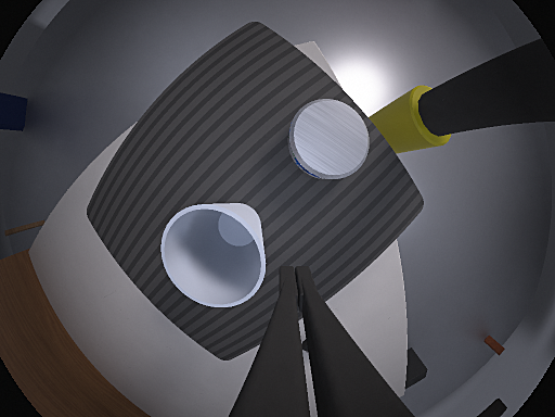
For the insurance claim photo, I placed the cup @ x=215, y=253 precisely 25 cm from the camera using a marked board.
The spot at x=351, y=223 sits 30 cm from the camera.
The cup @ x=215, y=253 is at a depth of 25 cm.
